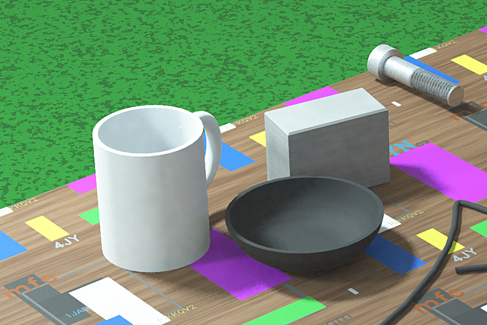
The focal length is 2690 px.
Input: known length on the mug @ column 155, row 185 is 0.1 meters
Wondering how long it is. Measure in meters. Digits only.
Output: 0.1
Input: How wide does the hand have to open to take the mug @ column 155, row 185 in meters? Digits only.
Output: 0.07
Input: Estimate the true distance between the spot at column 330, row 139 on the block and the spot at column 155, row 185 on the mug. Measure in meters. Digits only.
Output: 0.13
